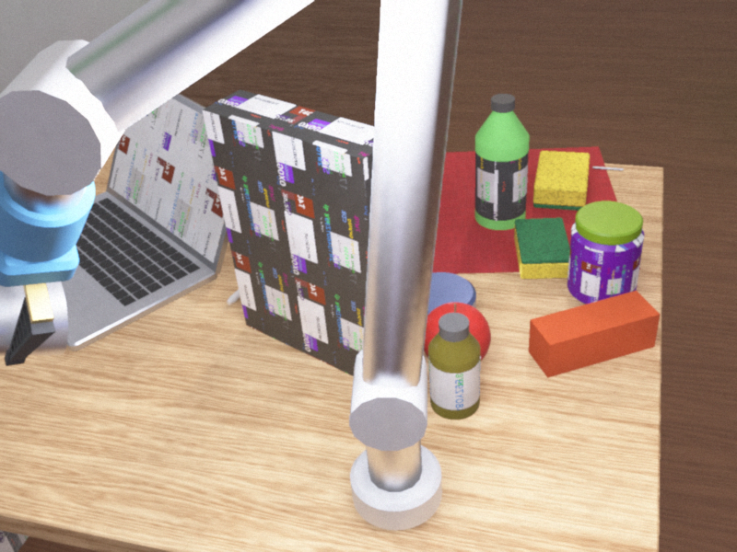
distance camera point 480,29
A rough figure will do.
roughly 393 cm
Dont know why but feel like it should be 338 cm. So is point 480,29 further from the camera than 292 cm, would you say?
yes
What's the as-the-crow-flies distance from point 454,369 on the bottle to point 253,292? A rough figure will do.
roughly 27 cm
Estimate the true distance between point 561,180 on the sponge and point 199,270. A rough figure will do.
roughly 51 cm
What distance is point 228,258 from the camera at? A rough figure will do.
roughly 115 cm
